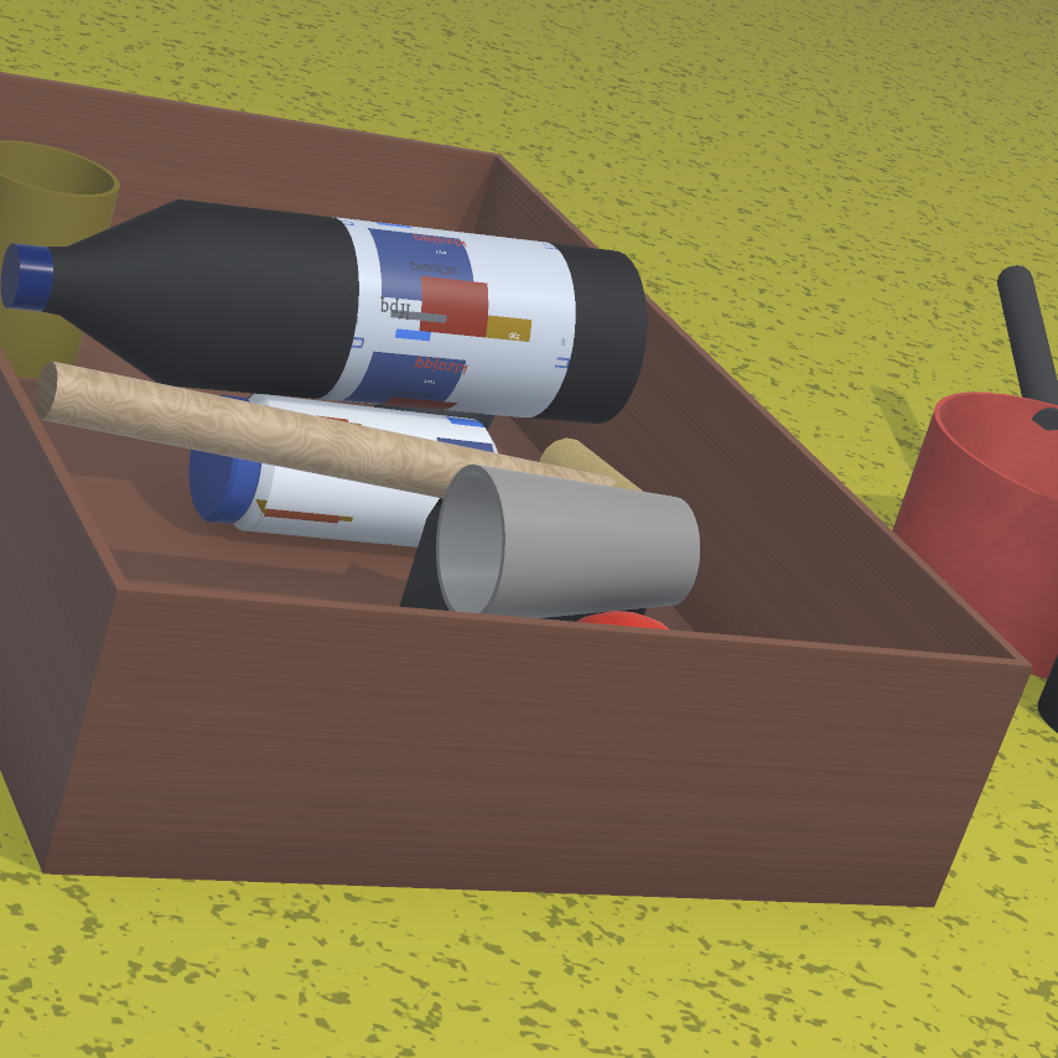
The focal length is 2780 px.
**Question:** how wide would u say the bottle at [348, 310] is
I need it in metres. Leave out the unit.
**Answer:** 0.086

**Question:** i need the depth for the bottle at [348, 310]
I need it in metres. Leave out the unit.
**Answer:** 1.303

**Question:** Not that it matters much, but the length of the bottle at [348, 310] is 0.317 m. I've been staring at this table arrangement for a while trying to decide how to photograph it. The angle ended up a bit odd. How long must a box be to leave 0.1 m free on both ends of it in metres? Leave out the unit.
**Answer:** 0.517

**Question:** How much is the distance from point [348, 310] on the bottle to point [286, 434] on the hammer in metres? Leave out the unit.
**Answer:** 0.118

